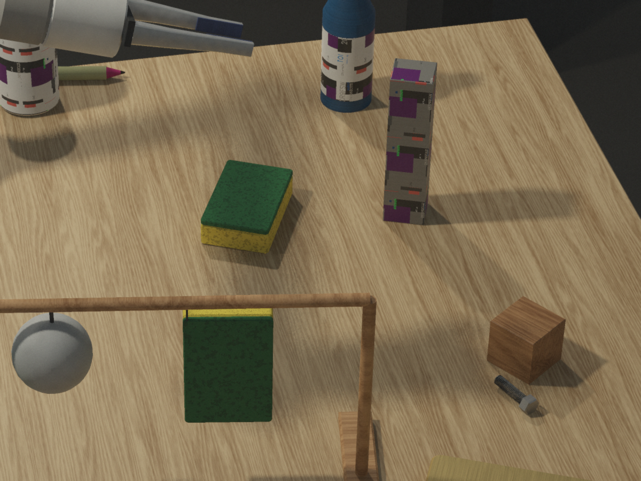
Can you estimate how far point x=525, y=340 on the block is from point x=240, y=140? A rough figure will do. 0.5 metres
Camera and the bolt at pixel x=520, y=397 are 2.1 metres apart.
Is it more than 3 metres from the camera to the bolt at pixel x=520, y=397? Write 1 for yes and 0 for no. 0
